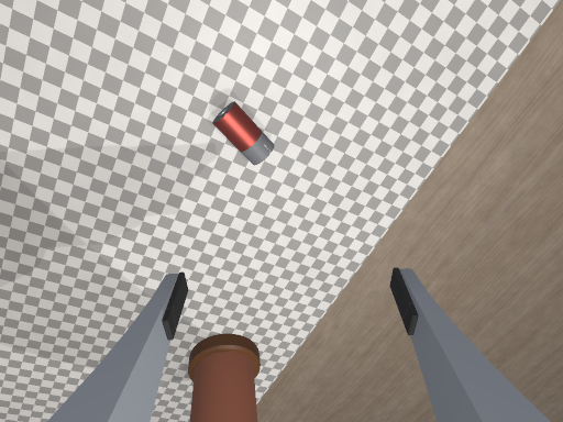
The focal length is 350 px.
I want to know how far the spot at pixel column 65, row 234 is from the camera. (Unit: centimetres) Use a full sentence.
Seen from the camera, the spot at pixel column 65, row 234 lies at a depth of 33.6 cm.

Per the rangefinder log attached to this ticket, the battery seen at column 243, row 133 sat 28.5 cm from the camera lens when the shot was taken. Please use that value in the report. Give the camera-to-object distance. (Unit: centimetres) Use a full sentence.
The depth of the battery seen at column 243, row 133 is 28.5 cm.

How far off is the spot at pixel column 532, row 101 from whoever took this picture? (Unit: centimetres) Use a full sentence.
The distance between the lens and the spot at pixel column 532, row 101 is 114.5 cm.

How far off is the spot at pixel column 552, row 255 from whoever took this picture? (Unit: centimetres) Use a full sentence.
The spot at pixel column 552, row 255 has a depth from the camera of 151.7 cm.

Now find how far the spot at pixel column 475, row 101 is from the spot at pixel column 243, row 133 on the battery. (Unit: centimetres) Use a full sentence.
In the real scene, the spot at pixel column 243, row 133 on the battery and the spot at pixel column 475, row 101 are separated by 22 cm, point to point.

